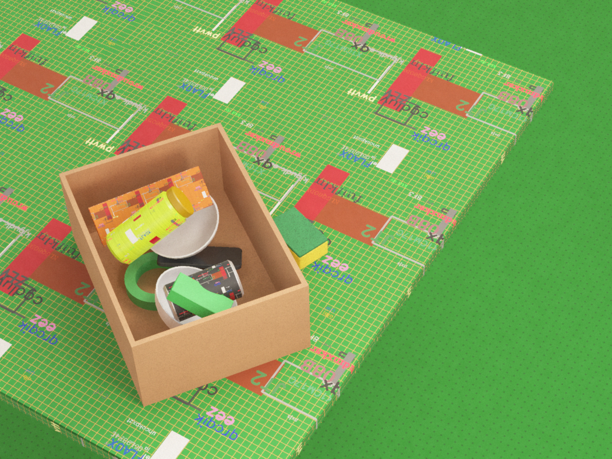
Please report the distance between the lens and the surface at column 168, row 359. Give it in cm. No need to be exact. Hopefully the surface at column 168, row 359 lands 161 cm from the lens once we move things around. 221
